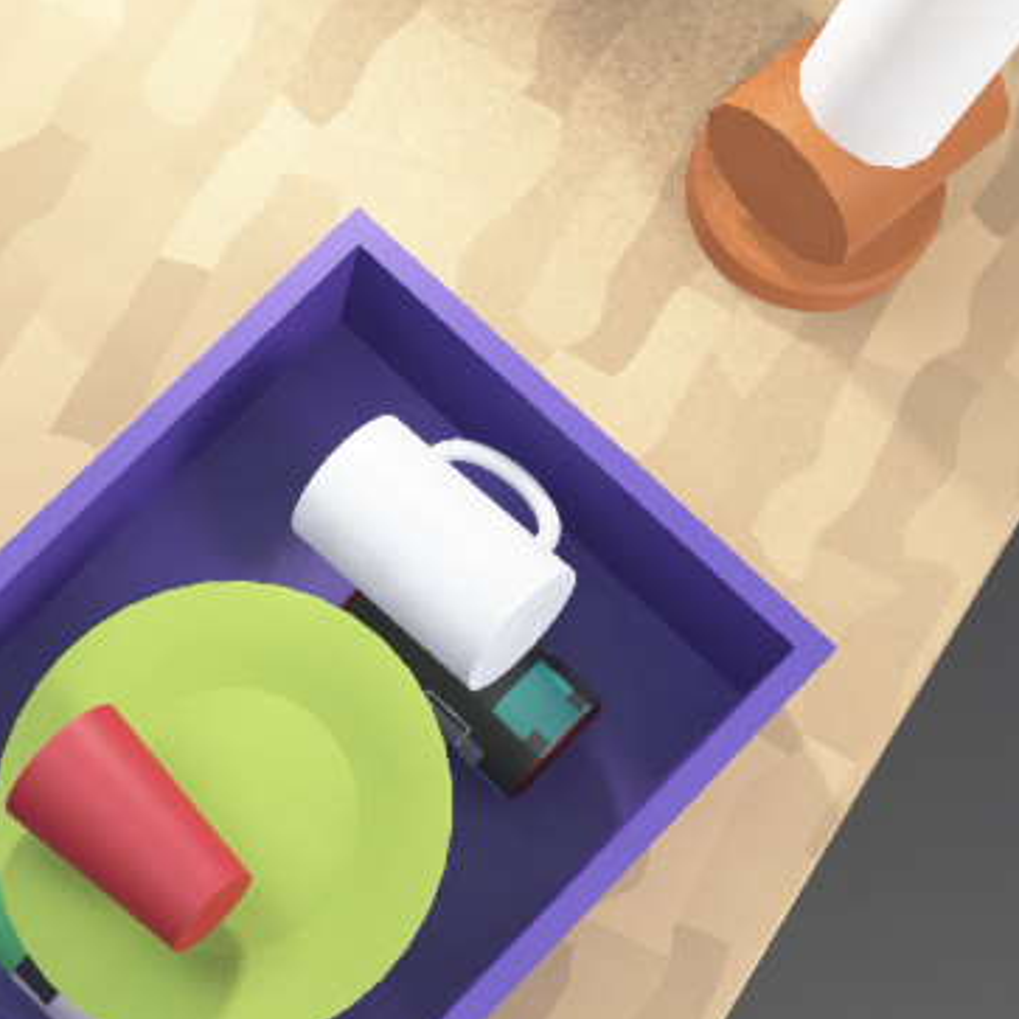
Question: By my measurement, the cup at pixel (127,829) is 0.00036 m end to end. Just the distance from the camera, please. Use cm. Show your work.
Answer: 0.00036 m can't be right, so I'll go by the picture.
Real size: about 10.8 cm
Edge pixels: (47, 744), (221, 919)
Apparent size = sqrt((221 - 47)^2 + (919 - 744)^2) = 247 px
Focal length: about 3010 px
Distance from the camera = focal length * real size / apparent size = 3010 * 10.8 / 247 = 131.6 cm
